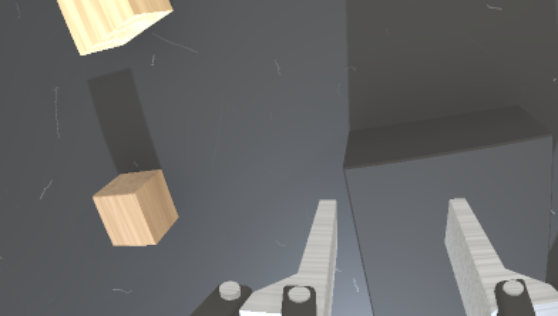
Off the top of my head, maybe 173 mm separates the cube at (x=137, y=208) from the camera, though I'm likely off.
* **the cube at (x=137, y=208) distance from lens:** 195 mm.
